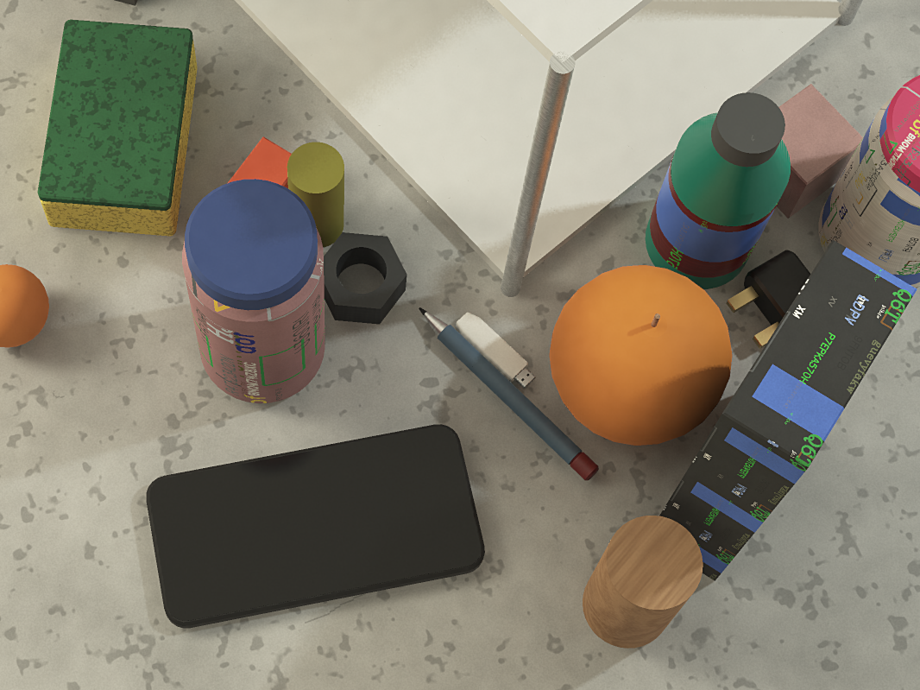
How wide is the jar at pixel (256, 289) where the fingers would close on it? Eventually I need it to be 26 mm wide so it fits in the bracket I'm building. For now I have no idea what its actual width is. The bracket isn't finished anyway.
59 mm
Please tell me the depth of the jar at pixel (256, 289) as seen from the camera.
753 mm
